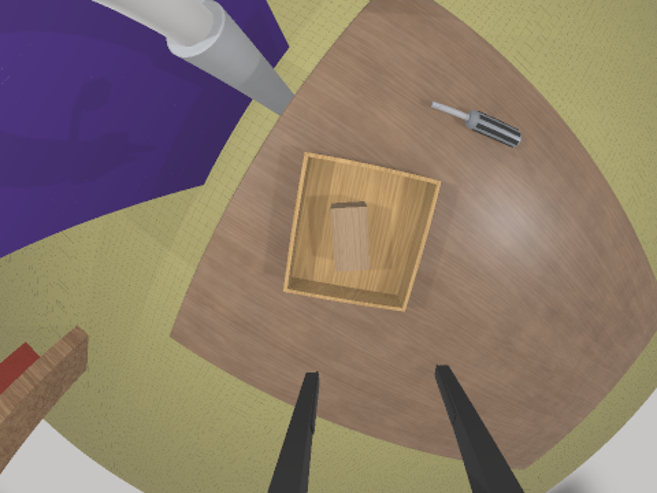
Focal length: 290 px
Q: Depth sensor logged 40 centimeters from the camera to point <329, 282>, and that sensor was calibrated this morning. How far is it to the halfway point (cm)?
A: 20 centimeters
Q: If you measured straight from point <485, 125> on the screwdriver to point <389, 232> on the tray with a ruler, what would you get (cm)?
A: 18.7 centimeters
